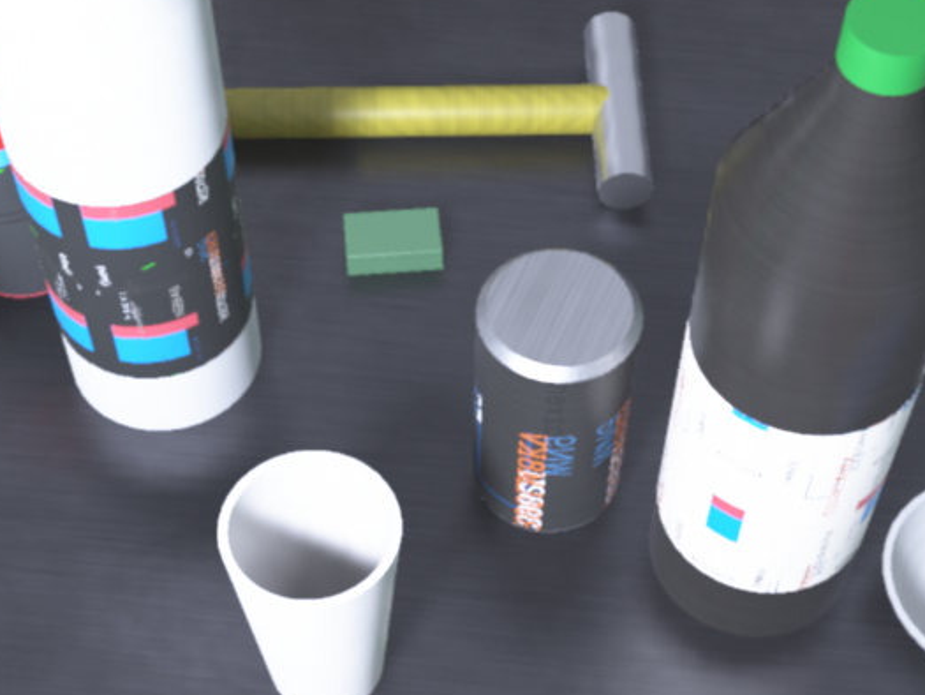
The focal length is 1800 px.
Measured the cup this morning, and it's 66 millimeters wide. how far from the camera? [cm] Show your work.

Physical size = 6.6 cm, as given
Edge pixels: (244, 611), (398, 547)
Size in pixels = √((398 - 244)² + (611 - 547)²) = 167 px
Distance = focal length · physical size / size in pixels = 1800 · 6.6 / 167 = 71.1 cm
